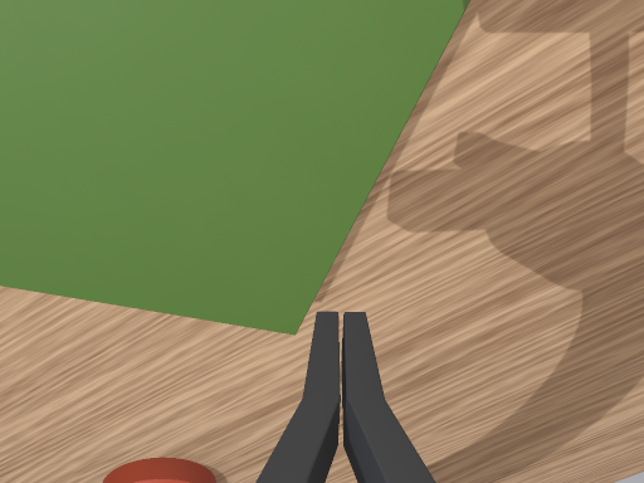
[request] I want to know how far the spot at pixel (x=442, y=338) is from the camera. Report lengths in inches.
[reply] Relative to the camera, the spot at pixel (x=442, y=338) sits at a depth of 13.8 in.
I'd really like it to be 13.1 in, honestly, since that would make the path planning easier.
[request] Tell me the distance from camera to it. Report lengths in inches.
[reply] The camera sees the spot at pixel (x=442, y=338) at a depth of 13.8 in.
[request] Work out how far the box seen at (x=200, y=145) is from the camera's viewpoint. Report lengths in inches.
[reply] Seen from the camera, the box seen at (x=200, y=145) lies at a depth of 7.9 in.
